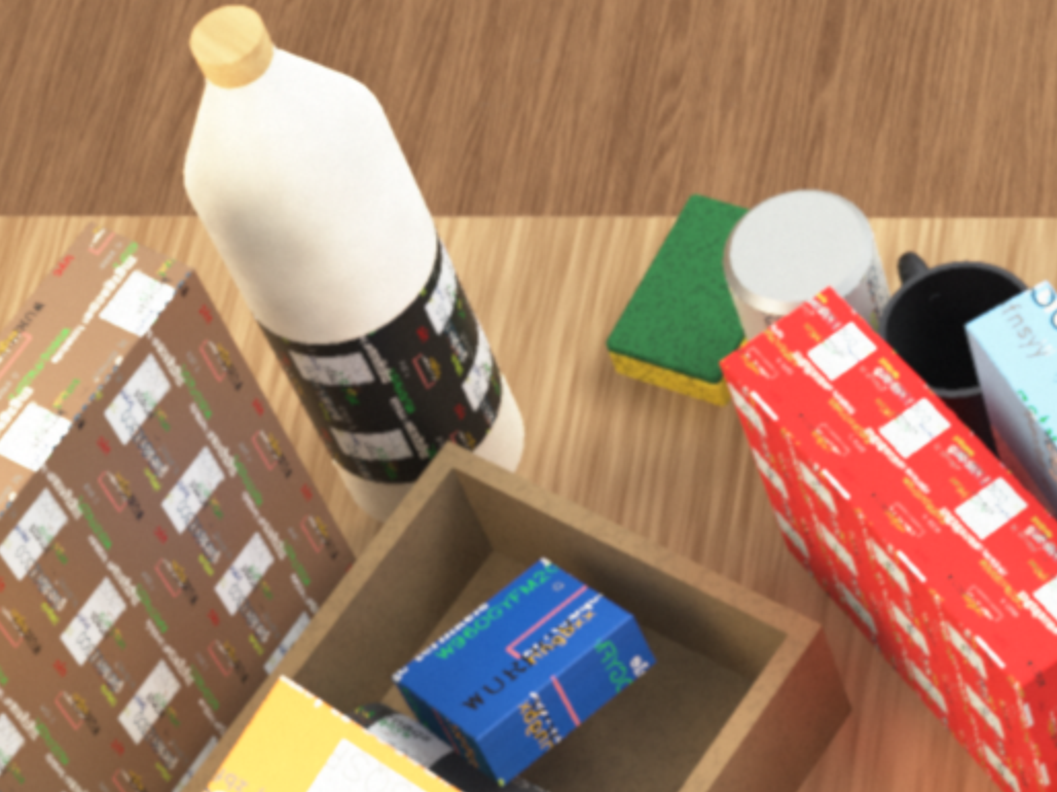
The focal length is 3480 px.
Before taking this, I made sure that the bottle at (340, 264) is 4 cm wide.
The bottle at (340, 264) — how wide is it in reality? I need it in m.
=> 0.04
